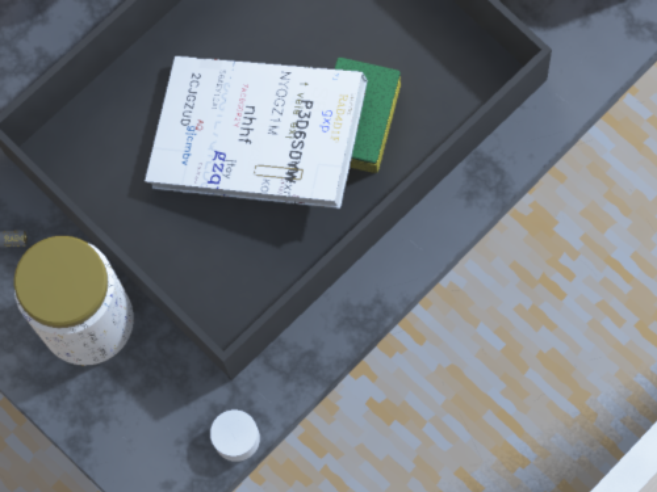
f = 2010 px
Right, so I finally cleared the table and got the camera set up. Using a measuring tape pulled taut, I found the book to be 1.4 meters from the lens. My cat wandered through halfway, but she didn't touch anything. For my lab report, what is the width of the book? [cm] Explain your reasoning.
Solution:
Distance from the camera ≈ 140.0 cm, as given
Edges: (249, 198), (263, 64)
Size in the image = √((263 − 249)² + (198 − 64)²) = 135 px
Actual size = distance from the camera × size in the image ÷ focal length = 140.0 × 135 ÷ 2010 = 9.4 cm
